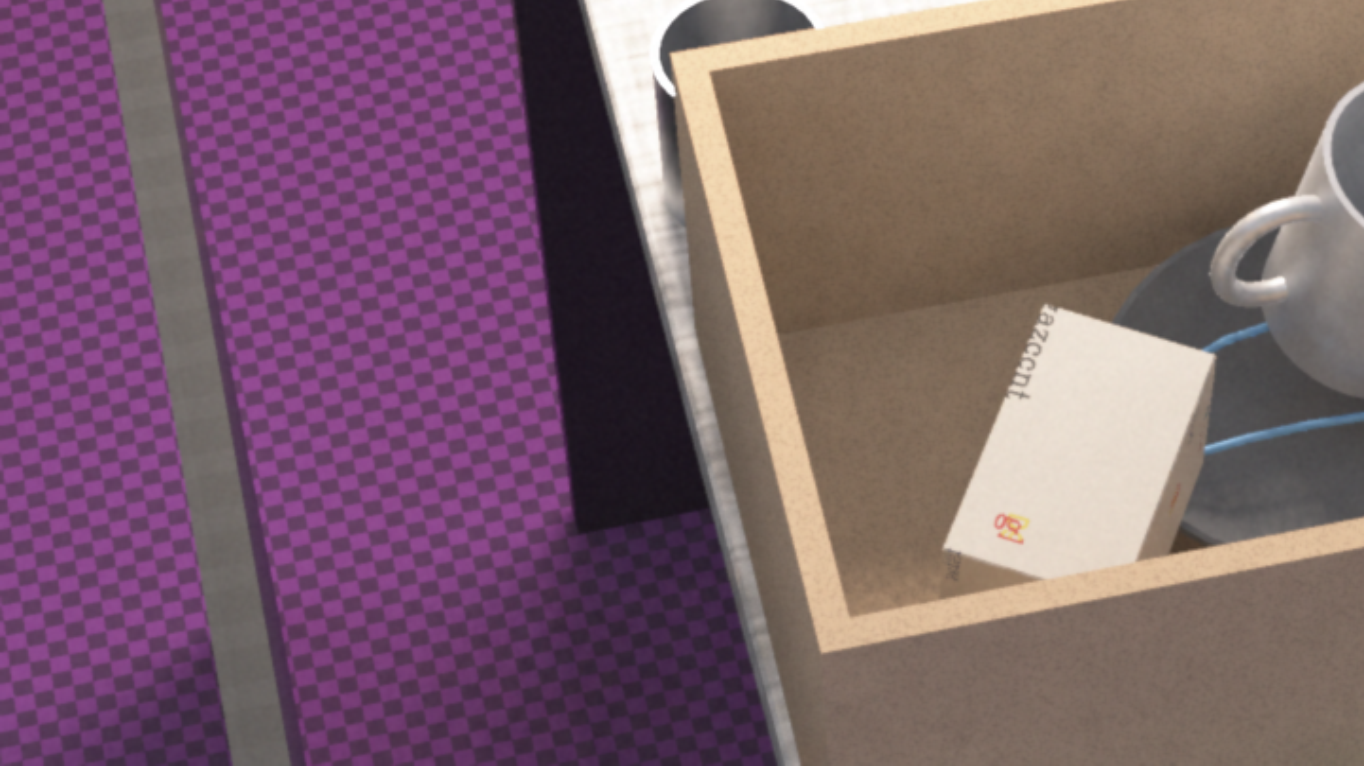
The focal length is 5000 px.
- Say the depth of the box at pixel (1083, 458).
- It's about 1.89 metres away.
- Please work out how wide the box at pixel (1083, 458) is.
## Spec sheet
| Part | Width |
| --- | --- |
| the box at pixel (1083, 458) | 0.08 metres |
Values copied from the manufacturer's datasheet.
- 0.08 metres wide.
